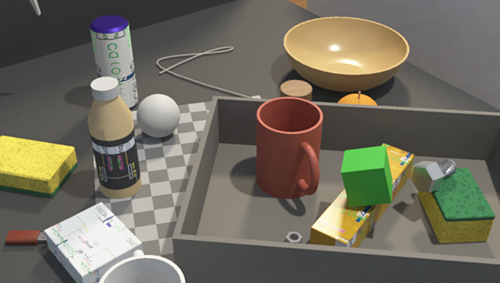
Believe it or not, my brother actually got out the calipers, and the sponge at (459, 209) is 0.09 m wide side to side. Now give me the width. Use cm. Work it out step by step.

True span = 9.0 cm (as stated)
No estimate is needed, so the answer is 9.0 cm.
